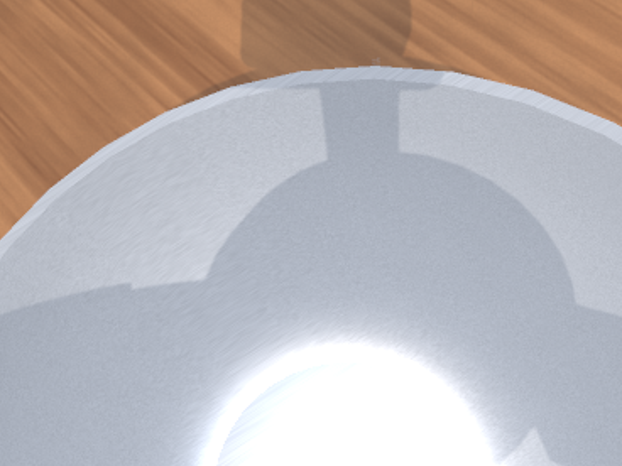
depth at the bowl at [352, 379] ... 16.9 centimetres.
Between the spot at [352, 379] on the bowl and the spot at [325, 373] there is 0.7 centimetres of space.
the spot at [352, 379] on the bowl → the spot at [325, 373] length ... 0.7 centimetres.
